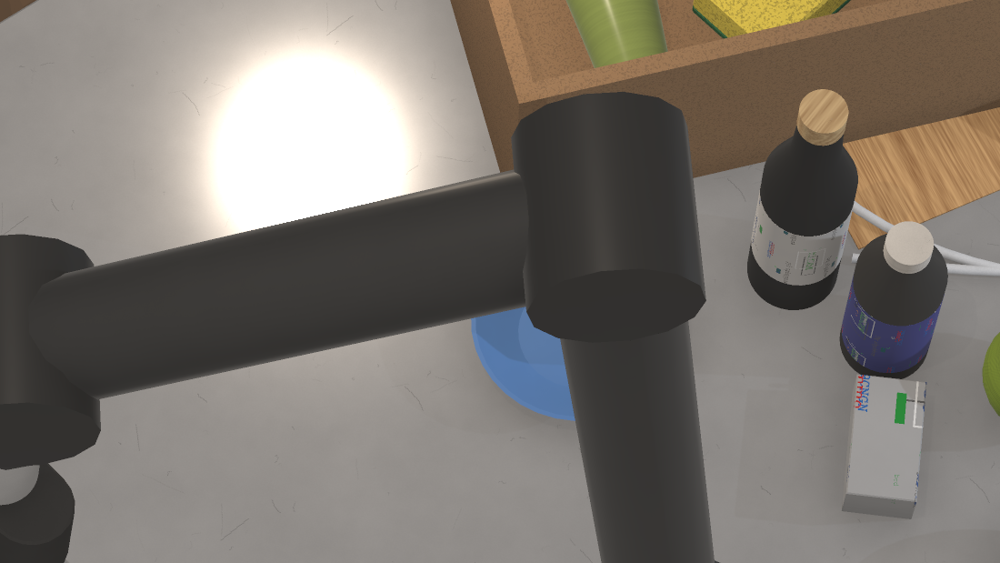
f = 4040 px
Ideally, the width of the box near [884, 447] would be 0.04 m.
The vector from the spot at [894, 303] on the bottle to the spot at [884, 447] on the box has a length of 0.1 m.
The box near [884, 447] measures 0.05 m across.
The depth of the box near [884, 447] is 2.59 m.
